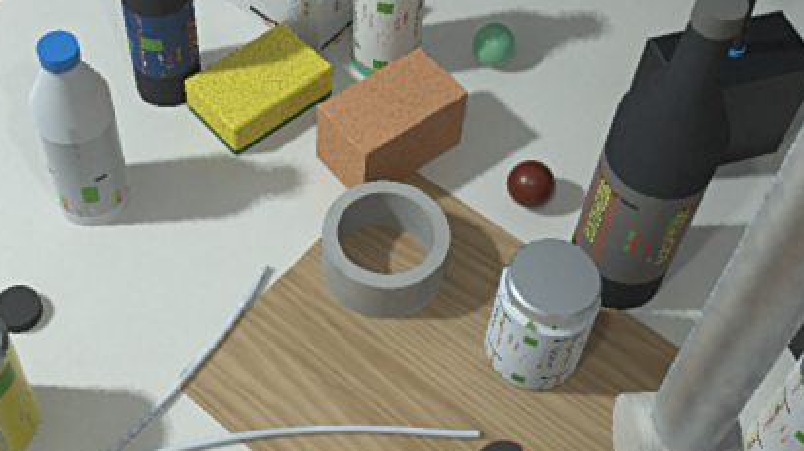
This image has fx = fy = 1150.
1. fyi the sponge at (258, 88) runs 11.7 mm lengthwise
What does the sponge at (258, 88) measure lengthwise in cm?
11.7 mm can't be right. It looks like about 11.7 cm.
